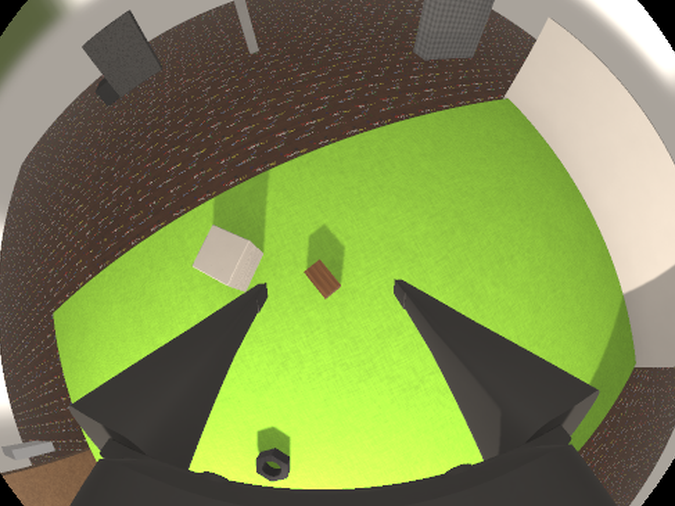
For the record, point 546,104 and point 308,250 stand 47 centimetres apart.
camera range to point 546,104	26 centimetres
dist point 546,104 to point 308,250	47 centimetres
